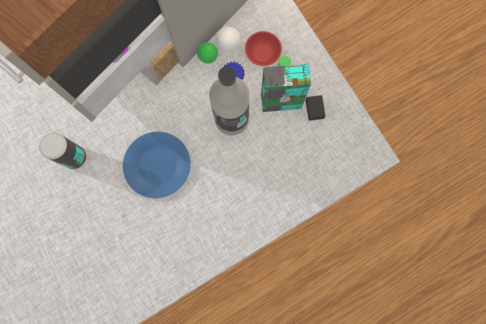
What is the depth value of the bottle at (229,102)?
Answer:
94.5 cm
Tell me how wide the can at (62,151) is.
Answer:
5 cm
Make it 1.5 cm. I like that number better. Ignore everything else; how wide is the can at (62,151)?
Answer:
5 cm
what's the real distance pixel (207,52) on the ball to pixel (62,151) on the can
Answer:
36.9 cm
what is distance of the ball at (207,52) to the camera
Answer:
114.4 cm
